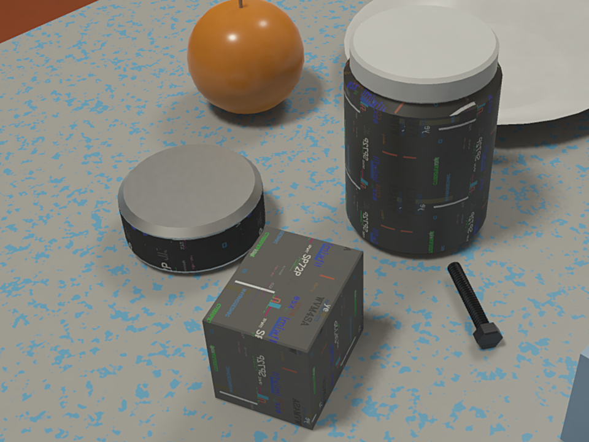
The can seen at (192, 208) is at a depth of 20.5 in.
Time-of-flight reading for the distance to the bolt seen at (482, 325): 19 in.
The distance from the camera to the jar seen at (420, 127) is 18.7 in.
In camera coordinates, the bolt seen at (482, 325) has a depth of 19 in.
